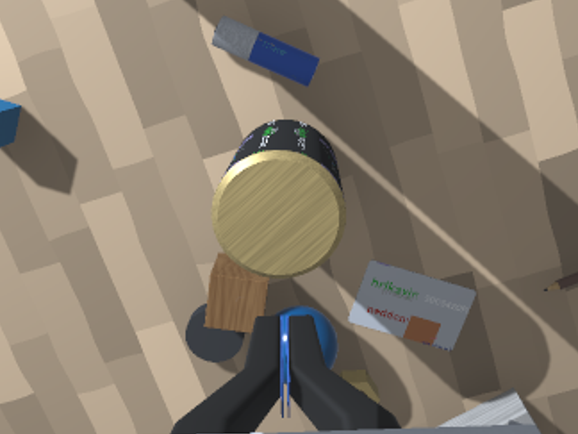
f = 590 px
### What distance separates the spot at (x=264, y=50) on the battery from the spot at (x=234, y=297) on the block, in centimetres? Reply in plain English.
Roughly 16.9 cm in a straight line.

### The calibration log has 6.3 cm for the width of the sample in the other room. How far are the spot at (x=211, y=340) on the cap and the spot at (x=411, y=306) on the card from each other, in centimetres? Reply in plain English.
About 15.4 cm.

